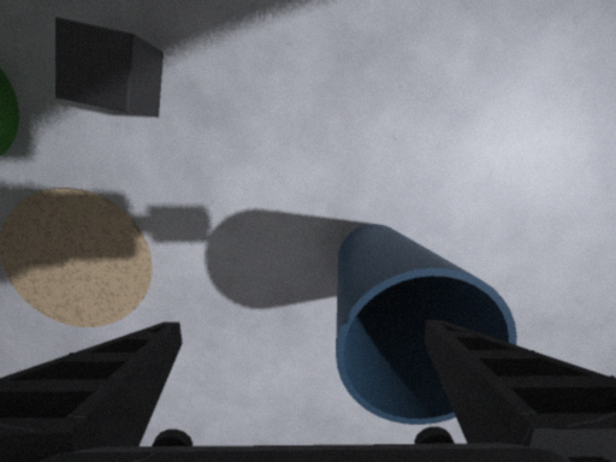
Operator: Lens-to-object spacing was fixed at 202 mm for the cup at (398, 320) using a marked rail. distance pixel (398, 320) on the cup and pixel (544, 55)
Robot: Straight line: 187 mm.
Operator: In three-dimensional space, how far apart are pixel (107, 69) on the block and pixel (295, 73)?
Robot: Straight line: 103 mm.
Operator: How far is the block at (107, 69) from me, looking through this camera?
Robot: Depth: 169 mm.
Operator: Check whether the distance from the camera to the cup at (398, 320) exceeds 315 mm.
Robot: No.
